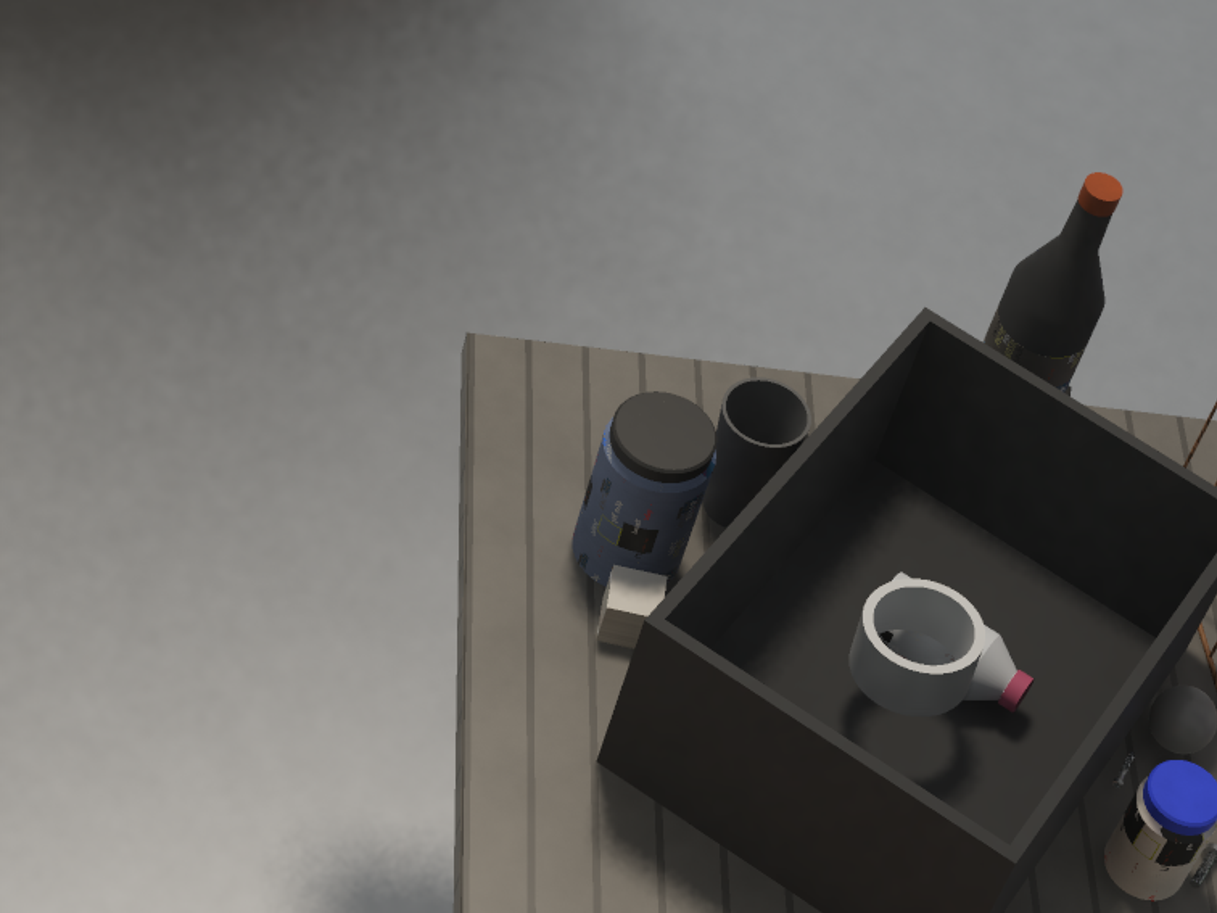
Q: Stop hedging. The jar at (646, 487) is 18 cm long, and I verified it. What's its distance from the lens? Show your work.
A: Real span = 18.0 cm (from the question)
Edges: (620, 566), (677, 395)
Span in the image = sqrt((677 - 620)^2 + (566 - 395)^2) = 180 px
Focal length ≈ 3130 px
Distance from the camera = focal length * real span / span in the image = 3130 * 18.0 / 180 = 313.0 cm
